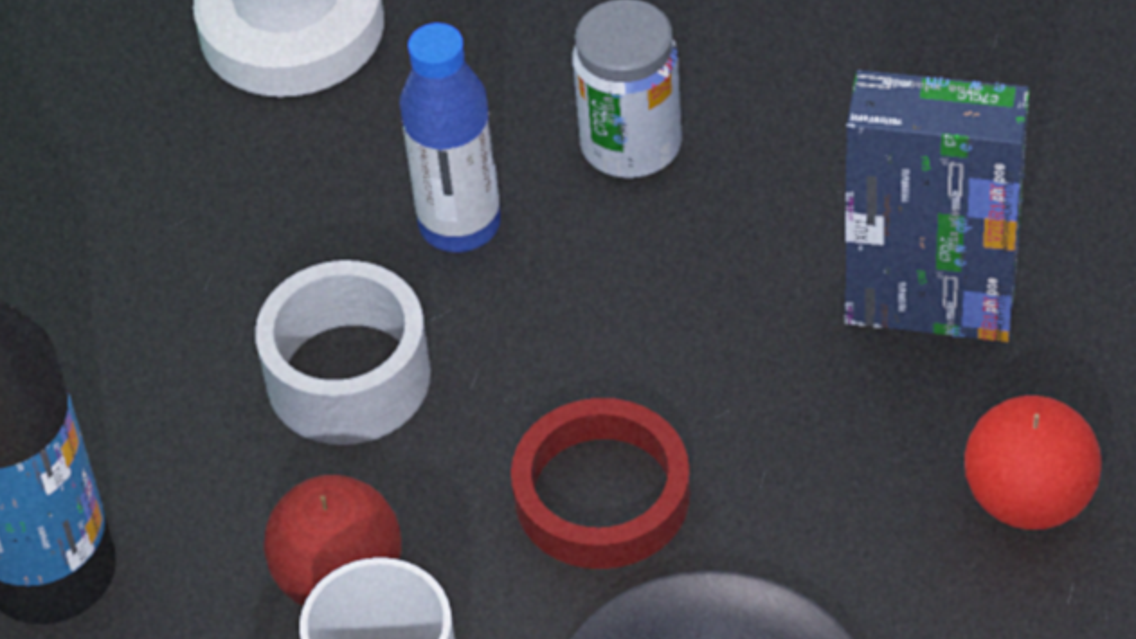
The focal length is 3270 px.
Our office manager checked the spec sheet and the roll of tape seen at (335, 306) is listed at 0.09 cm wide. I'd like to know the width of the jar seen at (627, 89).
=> approx. 0.06 m
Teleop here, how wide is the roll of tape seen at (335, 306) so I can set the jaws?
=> About 0.09 m, going by the photo. Is 0.09 cm a typo?
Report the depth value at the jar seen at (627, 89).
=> approx. 1.9 m
